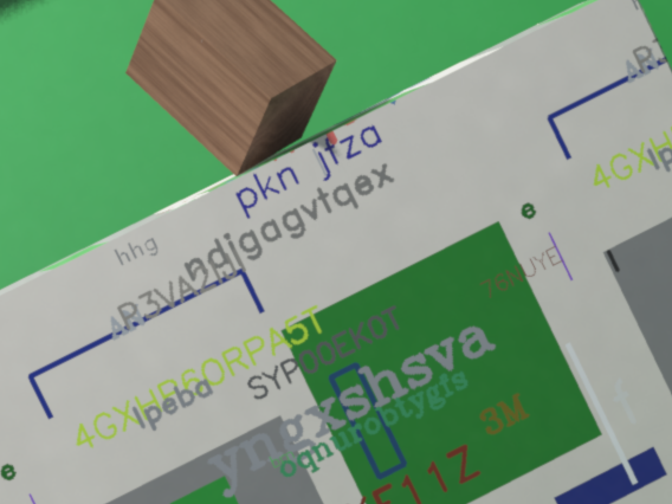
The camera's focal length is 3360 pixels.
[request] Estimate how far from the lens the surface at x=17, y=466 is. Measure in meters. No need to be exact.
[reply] roughly 0.89 m
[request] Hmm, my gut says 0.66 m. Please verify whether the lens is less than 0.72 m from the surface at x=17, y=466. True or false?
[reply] false
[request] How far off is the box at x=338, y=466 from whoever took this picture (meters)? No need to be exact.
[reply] roughly 0.91 m
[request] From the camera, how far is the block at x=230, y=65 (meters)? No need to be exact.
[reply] roughly 0.9 m
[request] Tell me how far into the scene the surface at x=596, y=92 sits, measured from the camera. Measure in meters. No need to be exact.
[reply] roughly 0.92 m
